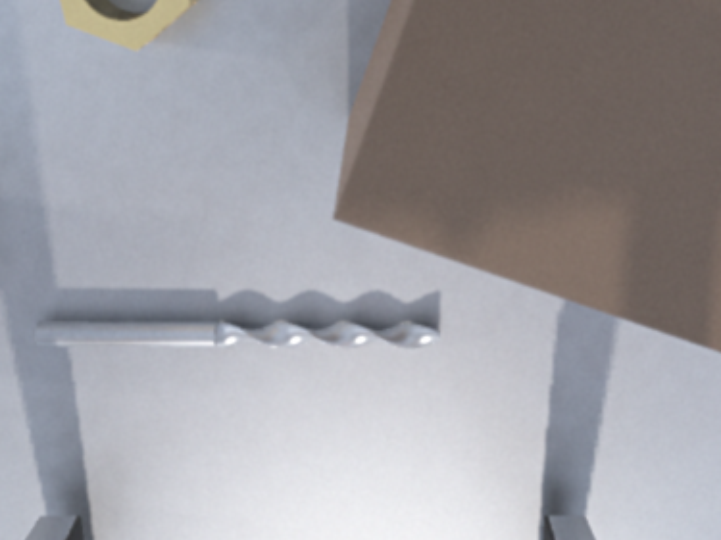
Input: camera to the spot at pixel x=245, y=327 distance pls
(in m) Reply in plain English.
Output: Close to 0.149 m.
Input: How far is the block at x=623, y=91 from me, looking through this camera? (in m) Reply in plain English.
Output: Around 0.091 m.
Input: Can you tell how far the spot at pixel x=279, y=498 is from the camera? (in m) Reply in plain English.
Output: Maybe 0.16 m.
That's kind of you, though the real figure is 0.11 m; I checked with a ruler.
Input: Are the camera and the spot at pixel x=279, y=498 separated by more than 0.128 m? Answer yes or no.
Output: no
